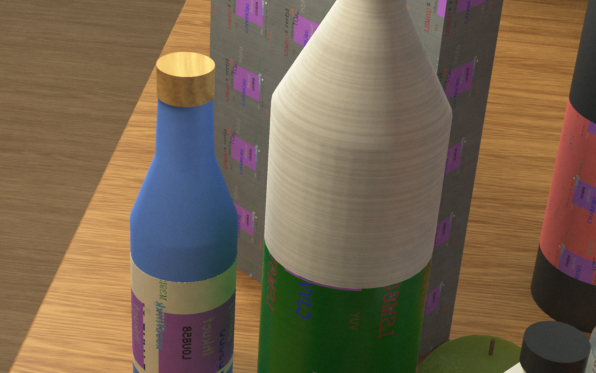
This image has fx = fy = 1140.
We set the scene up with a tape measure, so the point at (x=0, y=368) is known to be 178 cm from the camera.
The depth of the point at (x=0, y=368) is 178 cm.
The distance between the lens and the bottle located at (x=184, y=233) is 58 cm.
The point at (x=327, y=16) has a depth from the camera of 51 cm.
